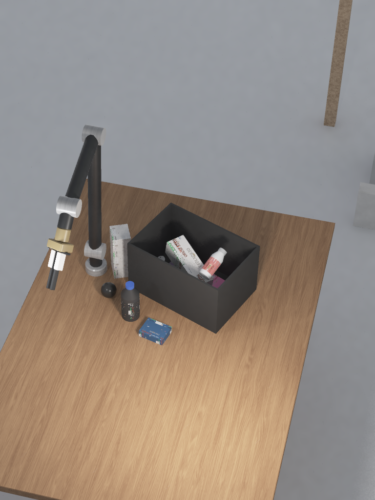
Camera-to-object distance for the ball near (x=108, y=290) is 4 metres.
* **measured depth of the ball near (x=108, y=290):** 4 metres
